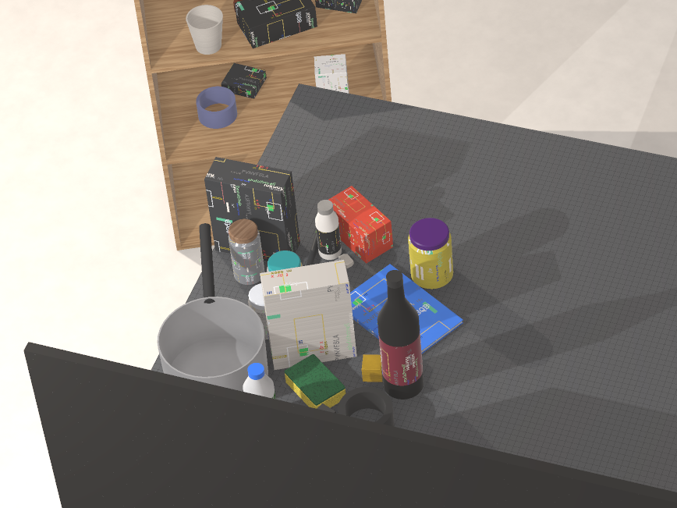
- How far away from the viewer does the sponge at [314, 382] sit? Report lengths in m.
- About 5.02 m
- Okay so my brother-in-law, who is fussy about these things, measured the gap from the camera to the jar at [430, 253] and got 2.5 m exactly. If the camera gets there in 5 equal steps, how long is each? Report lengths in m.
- 0.5 m
